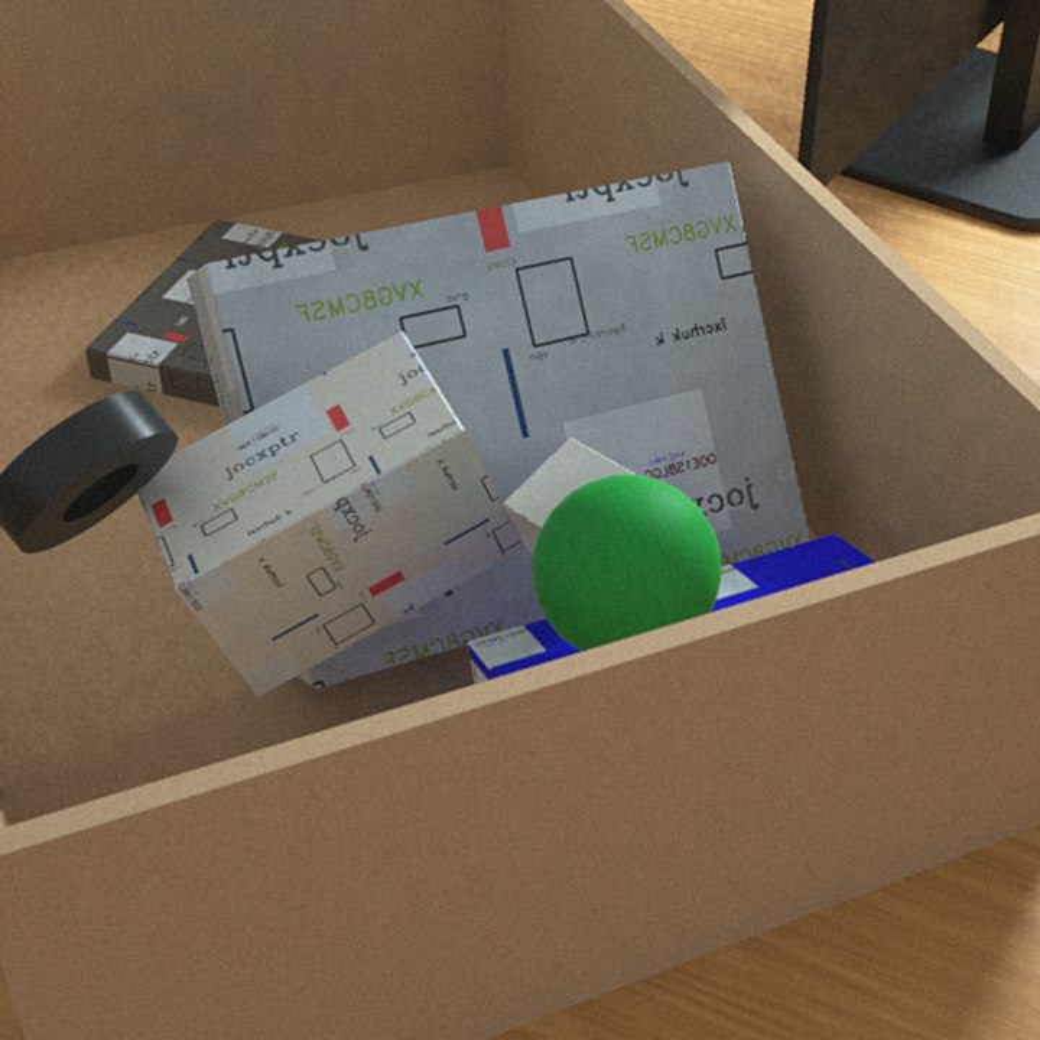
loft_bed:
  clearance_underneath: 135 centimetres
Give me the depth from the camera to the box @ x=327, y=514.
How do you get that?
Actual size ≈ 11.5 cm
Opposite edges: (181, 594), (466, 435)
Size in pixels = √((466 − 181)² + (594 − 435)²) = 326 px
Focal length ≈ 1740 px
Distance = focal length × actual size / size in pixels = 1740 × 11.5 / 326 = 61.4 cm
